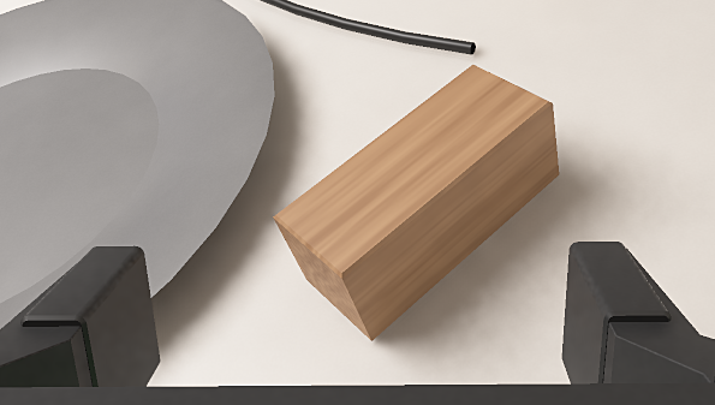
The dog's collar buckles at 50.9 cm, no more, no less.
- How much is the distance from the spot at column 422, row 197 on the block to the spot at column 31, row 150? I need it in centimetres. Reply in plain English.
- roughly 18.8 cm
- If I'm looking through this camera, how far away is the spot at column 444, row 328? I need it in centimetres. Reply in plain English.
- That's 20.1 cm.
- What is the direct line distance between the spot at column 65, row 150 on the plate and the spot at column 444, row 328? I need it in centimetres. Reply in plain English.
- That's roughly 18 cm.
